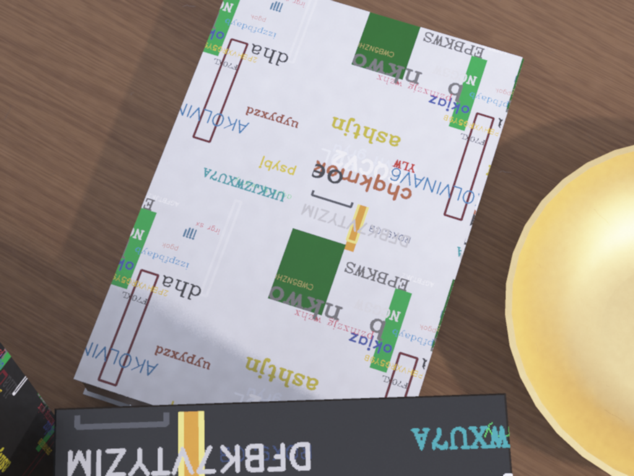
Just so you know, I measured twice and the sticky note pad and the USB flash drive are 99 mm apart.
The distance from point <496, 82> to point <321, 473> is 295 mm.
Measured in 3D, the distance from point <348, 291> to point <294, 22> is 143 mm.
